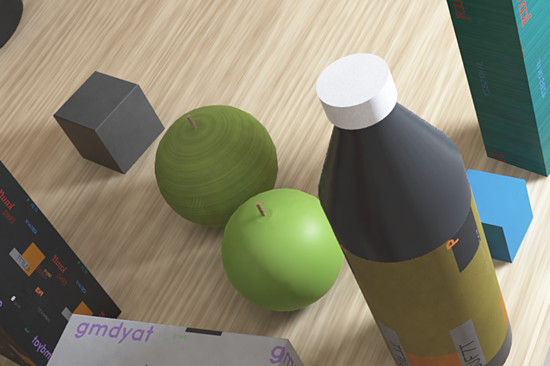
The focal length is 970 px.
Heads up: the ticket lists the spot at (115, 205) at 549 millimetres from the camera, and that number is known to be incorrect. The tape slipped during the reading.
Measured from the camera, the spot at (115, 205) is 683 millimetres away.
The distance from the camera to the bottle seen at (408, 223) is 403 millimetres.
